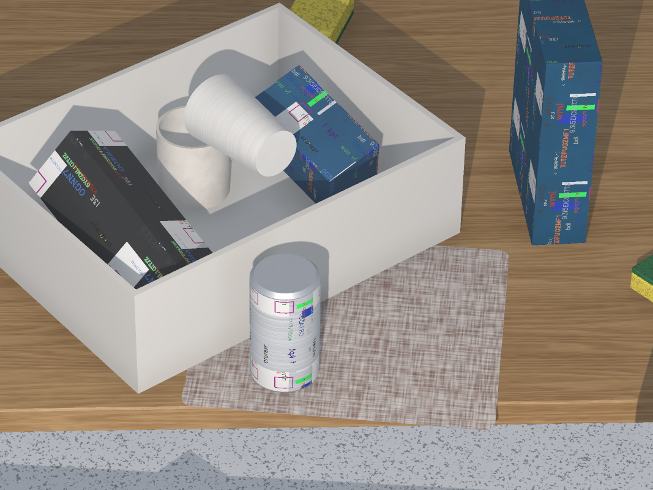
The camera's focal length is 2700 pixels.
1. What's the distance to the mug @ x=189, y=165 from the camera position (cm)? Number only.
272
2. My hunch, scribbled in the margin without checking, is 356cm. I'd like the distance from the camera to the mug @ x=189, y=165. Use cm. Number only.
272
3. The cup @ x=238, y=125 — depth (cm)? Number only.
264
